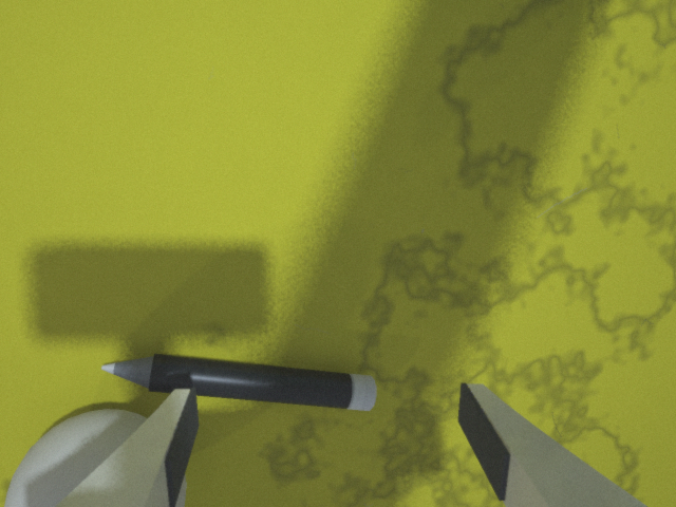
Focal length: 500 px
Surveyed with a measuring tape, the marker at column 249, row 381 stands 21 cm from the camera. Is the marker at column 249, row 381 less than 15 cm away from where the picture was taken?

No

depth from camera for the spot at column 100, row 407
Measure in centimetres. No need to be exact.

21 cm

